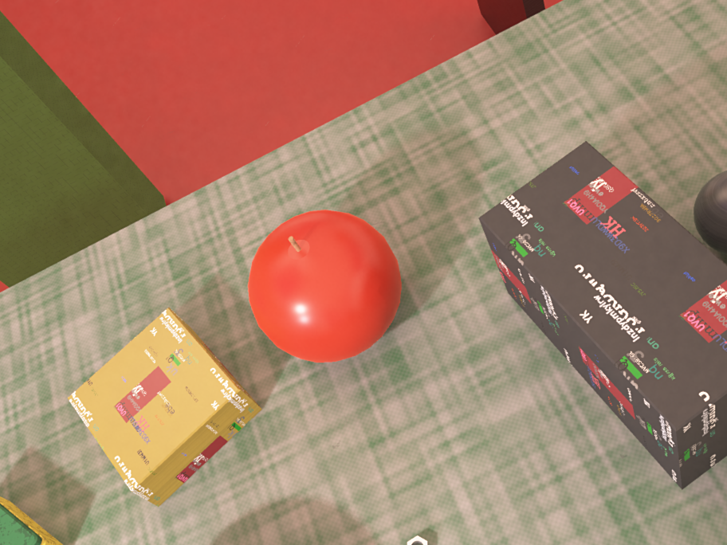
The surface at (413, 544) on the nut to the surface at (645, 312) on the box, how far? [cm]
15.4
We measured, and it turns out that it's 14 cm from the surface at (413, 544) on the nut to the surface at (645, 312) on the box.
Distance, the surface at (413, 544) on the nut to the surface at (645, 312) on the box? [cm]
14
